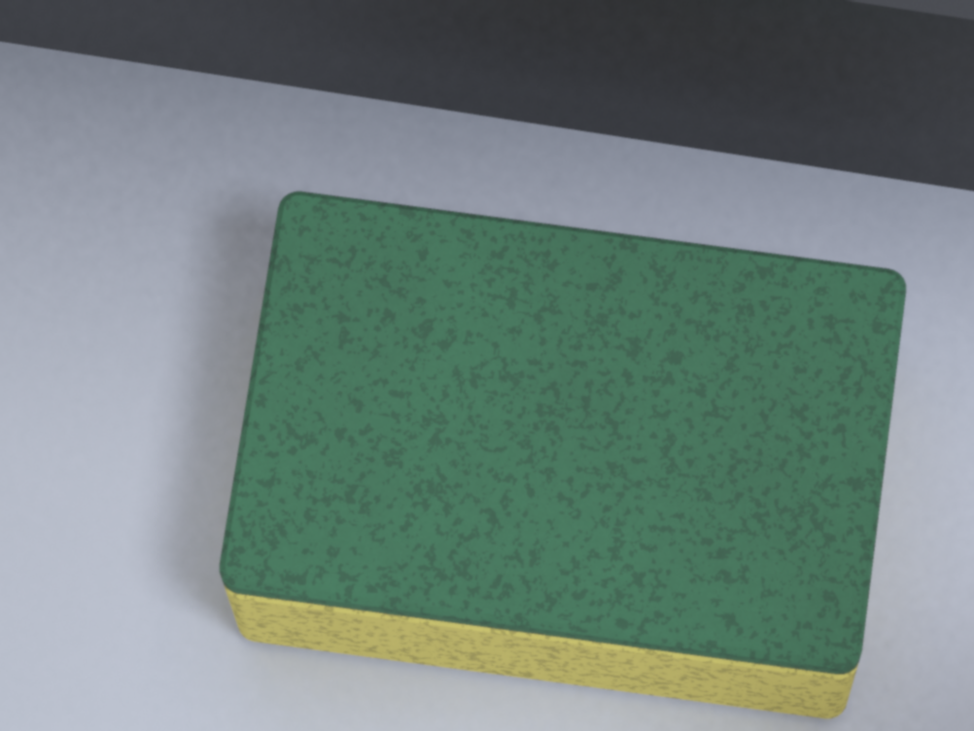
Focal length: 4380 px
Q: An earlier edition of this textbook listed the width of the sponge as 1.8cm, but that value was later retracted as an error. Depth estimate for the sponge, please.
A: 64.8cm
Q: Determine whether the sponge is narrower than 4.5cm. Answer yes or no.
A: No
